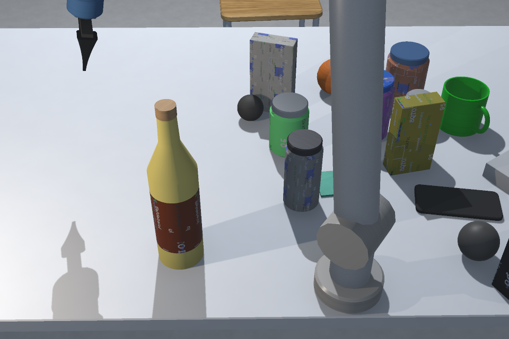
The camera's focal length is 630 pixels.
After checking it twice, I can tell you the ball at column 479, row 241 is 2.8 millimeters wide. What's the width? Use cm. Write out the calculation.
2.8 millimeters can't be right, so I'll go by the picture.
Depth ~ 101.8 cm
Edges: (457, 241), (499, 241)
Size in the image = 499 - 457 = 42 px
Real size = depth * size in the image / focal length = 101.8 * 42 / 630 = 6.8 cm
